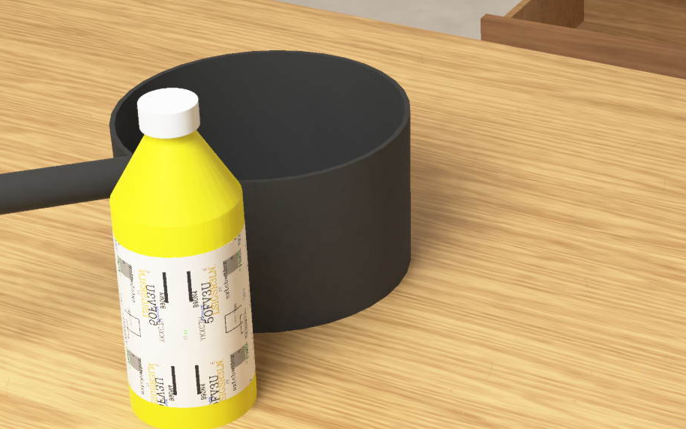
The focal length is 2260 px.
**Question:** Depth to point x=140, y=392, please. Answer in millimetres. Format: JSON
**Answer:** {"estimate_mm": 1166}

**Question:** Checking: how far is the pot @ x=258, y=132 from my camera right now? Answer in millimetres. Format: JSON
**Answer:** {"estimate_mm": 1370}

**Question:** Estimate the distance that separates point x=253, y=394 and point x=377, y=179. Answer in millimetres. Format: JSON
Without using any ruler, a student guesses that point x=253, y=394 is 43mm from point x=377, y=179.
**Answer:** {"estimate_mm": 141}

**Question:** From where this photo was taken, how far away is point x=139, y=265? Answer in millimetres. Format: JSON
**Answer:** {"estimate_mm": 1123}

